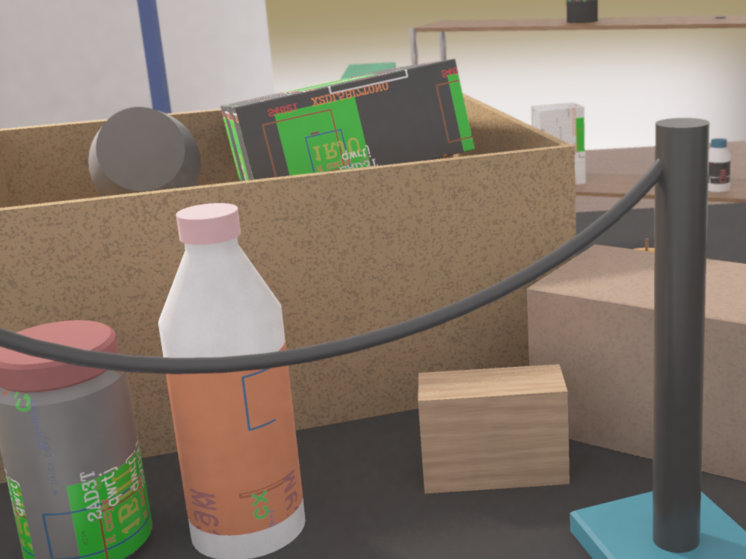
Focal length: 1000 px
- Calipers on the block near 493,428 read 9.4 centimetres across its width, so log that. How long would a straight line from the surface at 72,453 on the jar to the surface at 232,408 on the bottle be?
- about 8.9 centimetres
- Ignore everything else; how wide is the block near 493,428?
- 9.4 centimetres
